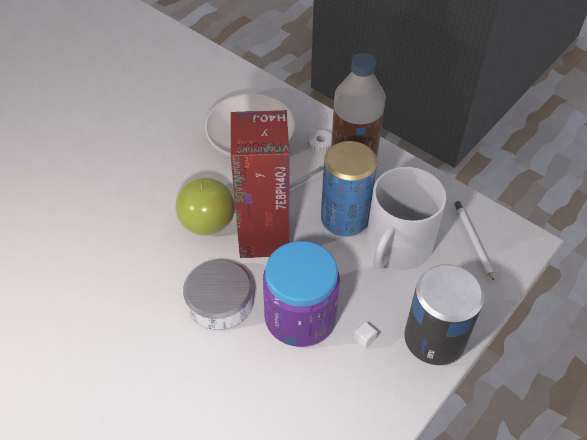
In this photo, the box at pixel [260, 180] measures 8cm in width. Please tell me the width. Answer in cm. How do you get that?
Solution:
Actual size = 8.0 cm (as stated)
No estimate is needed, so the answer is 8.0 cm.
